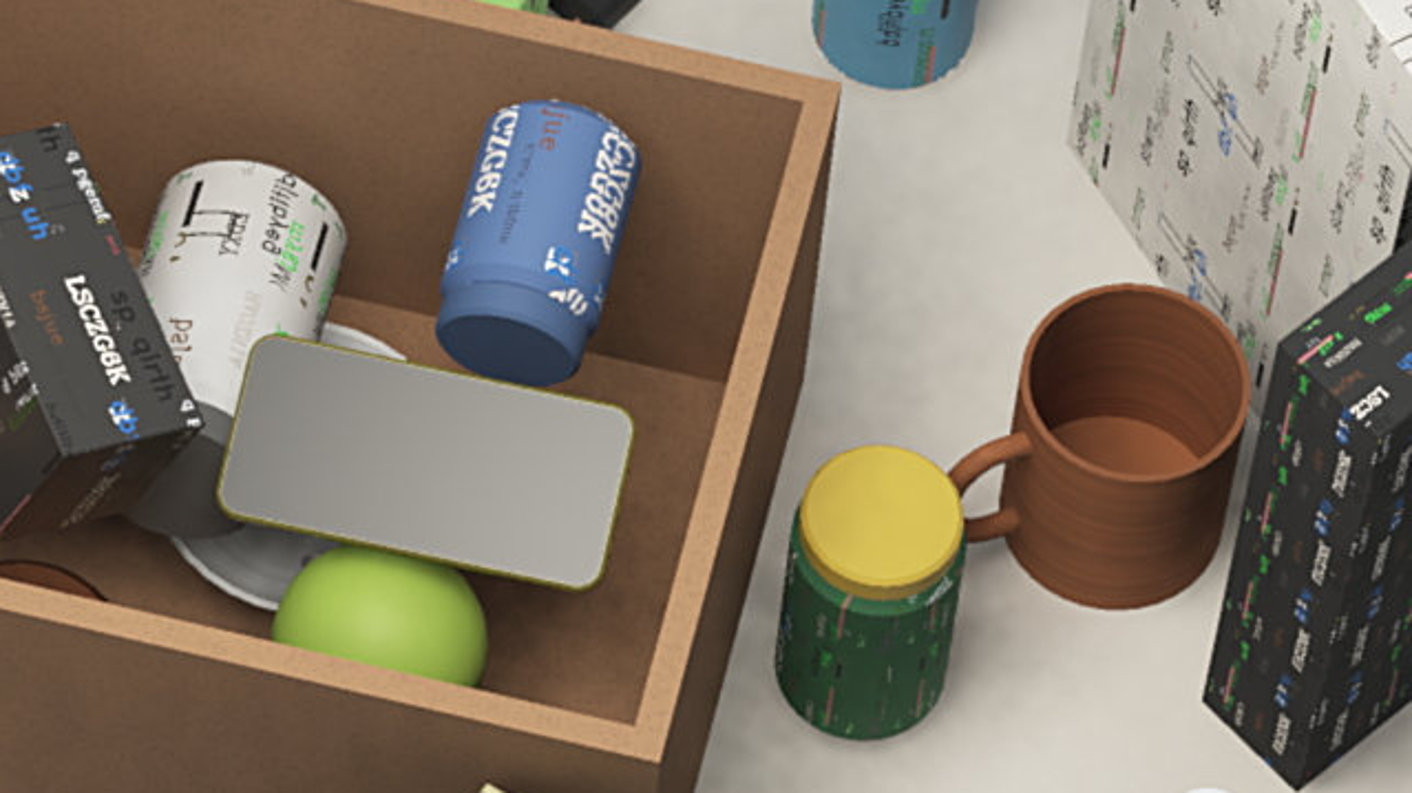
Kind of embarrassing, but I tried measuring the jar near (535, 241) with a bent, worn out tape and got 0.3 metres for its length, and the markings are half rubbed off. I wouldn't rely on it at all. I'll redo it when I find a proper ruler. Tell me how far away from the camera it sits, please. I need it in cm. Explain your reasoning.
Real span ≈ 10.7 cm
Endpoints: (498, 378), (576, 104)
Span in the image = √((576 - 498)² + (378 - 104)²) = 285 px
Focal length ≈ 9090 px
Distance from the camera = focal length × real span / span in the image = 9090 × 10.7 / 285 = 341.3 cm
